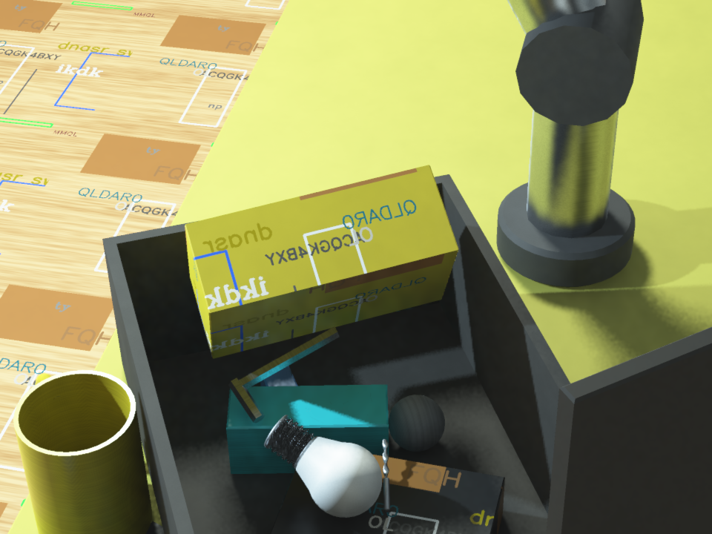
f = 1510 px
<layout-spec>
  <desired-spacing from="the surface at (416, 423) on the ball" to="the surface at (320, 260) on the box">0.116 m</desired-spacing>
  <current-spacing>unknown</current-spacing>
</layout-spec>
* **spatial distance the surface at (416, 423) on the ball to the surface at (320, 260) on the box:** 0.145 m
